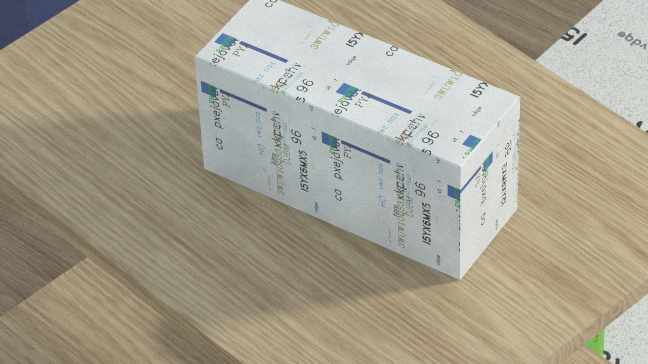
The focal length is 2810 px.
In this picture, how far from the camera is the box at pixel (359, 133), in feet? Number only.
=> 5.2
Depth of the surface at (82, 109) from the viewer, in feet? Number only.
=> 5.6
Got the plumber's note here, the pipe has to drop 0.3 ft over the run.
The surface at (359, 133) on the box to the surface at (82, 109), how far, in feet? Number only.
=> 0.7
